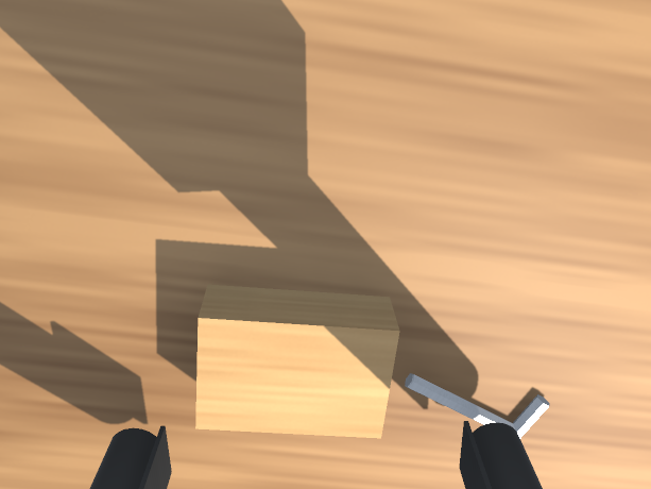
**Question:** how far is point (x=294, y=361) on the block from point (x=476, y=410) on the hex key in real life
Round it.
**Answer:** about 5 centimetres

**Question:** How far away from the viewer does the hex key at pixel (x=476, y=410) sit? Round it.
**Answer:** about 16 centimetres

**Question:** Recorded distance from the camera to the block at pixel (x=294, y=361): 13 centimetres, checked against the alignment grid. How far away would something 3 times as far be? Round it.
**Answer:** 39 centimetres

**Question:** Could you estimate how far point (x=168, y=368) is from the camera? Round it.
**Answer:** about 15 centimetres

